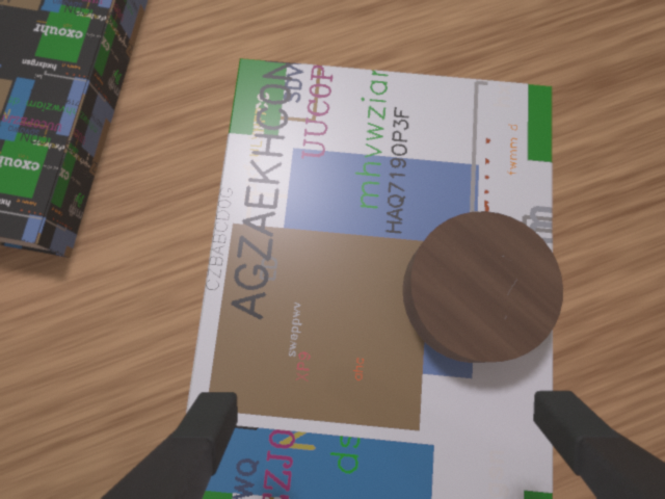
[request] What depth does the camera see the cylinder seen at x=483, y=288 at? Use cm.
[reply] about 17.7 centimetres
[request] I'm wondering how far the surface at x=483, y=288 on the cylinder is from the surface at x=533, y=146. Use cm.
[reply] about 7.2 centimetres
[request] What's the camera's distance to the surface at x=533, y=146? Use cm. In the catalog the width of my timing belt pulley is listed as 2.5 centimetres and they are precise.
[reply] about 21.1 centimetres
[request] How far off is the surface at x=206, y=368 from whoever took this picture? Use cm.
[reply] about 19 centimetres
